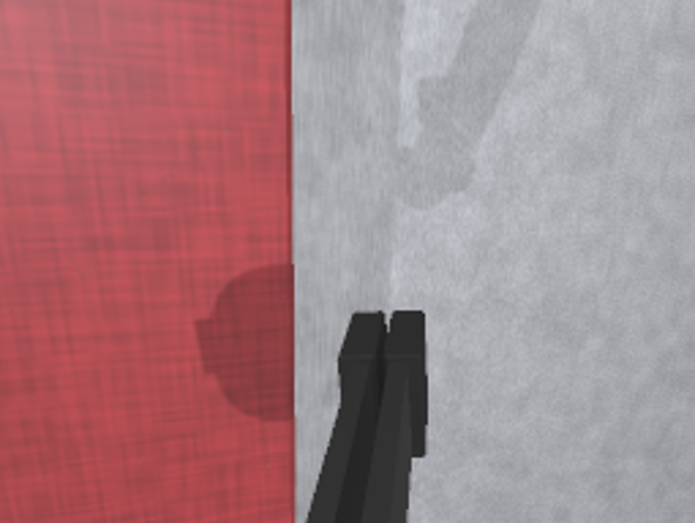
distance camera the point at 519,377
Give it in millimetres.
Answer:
1230 mm, roughly.
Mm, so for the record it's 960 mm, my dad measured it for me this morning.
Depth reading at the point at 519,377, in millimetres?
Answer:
It's 960 mm.
